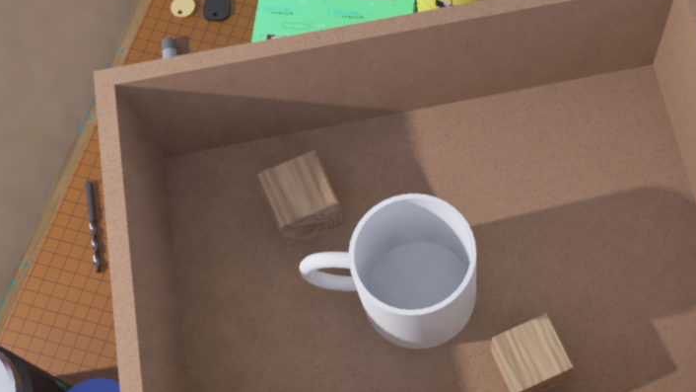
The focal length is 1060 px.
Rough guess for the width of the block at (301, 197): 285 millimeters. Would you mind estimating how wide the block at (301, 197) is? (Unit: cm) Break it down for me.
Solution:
Depth ~ 72.5 cm
Edges: (271, 210), (329, 185)
Span in pixels = sqrt((329 - 271)**2 + (210 - 185)**2) = 63 px
True span = depth * span in pixels / focal length = 72.5 * 63 / 1060 = 4.3 cm
